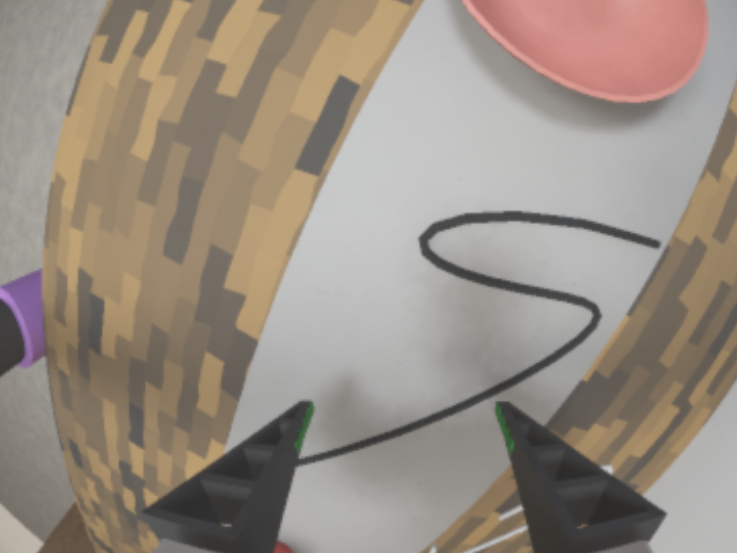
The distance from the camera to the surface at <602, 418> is 9.1 inches.
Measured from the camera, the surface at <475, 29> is 6.6 inches away.
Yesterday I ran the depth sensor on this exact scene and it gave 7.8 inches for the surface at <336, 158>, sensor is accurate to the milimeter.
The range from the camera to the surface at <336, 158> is 7.8 inches.
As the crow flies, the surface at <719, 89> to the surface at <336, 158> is 10.8 inches.
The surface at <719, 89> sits 5.8 inches from the camera.
